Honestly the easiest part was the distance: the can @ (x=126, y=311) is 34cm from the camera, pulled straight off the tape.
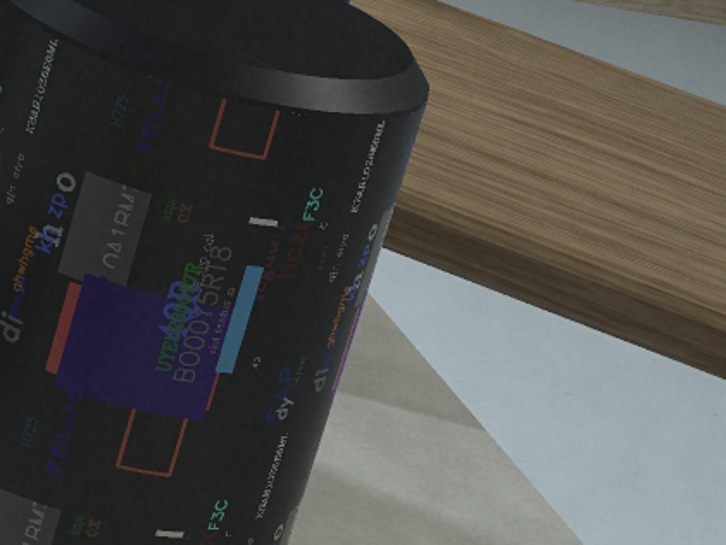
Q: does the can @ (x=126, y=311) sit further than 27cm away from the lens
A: yes
